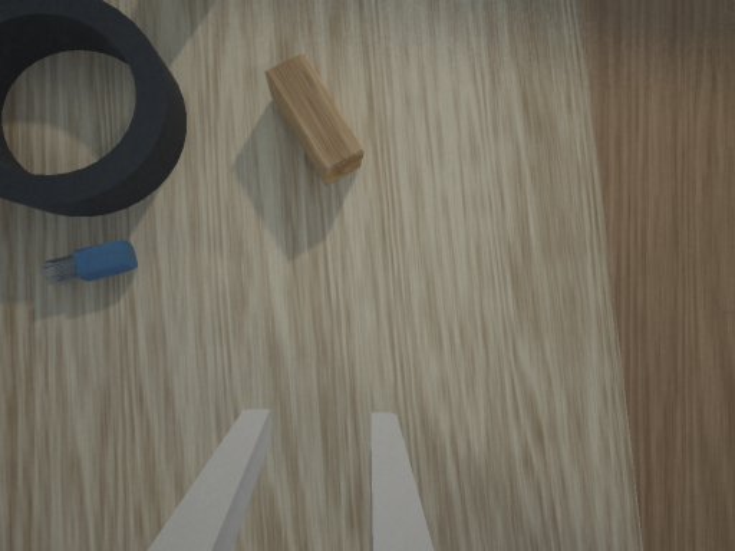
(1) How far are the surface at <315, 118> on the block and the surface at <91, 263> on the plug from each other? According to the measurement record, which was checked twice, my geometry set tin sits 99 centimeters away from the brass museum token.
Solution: Roughly 13 centimeters
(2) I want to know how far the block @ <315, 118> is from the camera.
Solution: Roughly 17 centimeters
